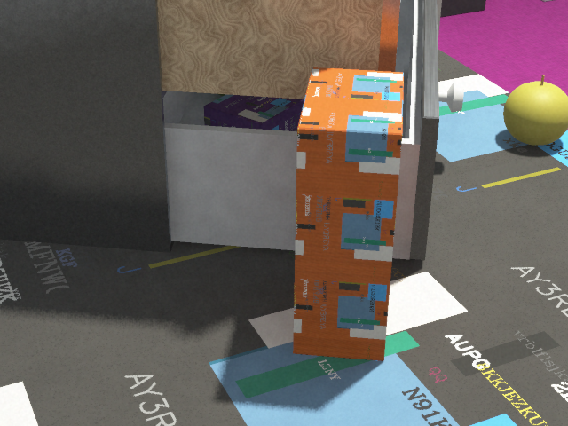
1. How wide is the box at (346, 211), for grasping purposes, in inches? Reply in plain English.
That'd be about 2.5 in.
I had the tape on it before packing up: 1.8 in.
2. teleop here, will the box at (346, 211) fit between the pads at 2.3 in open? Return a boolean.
True
